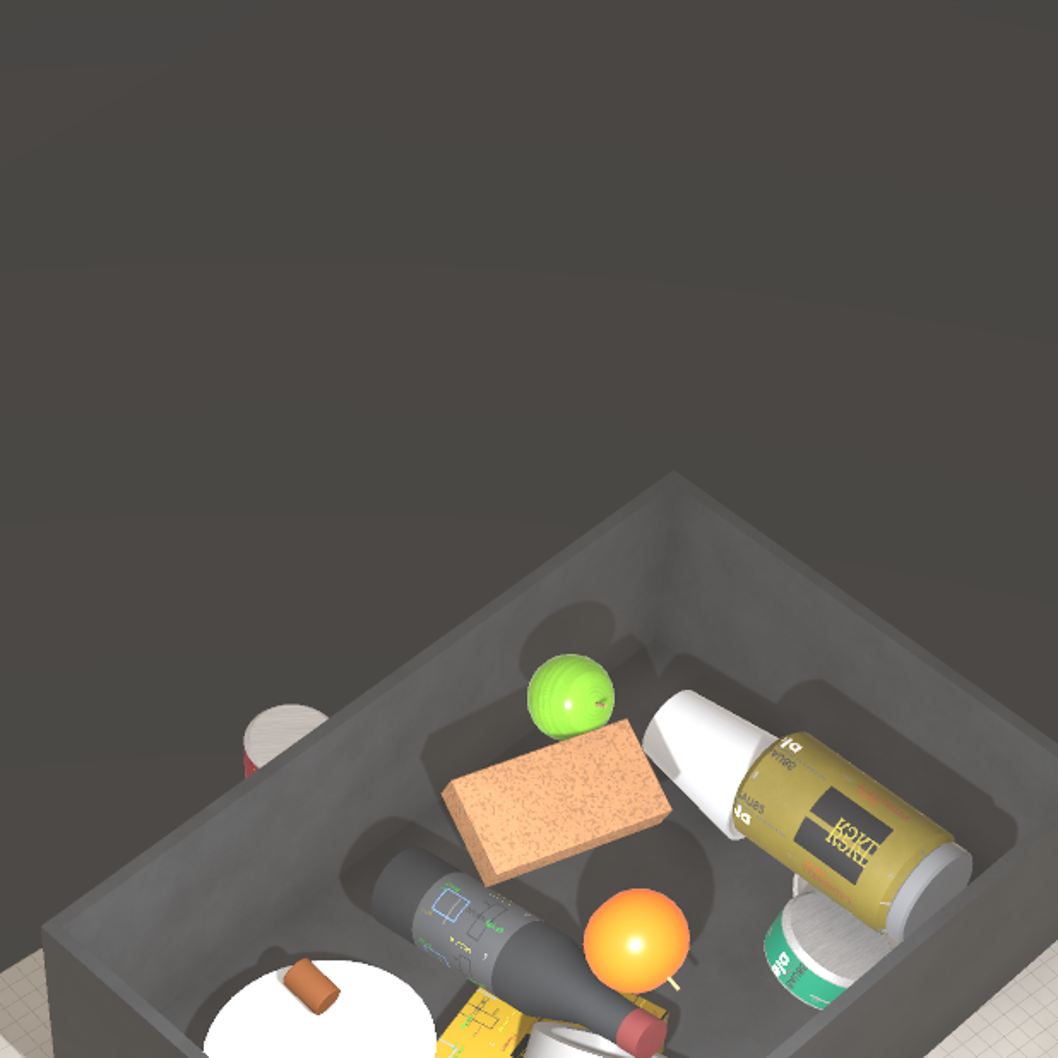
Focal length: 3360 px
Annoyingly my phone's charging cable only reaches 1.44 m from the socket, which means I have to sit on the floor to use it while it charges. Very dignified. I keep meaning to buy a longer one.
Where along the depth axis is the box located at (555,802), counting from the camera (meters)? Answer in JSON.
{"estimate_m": 2.28}
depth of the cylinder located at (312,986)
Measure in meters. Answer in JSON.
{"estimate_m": 2.27}
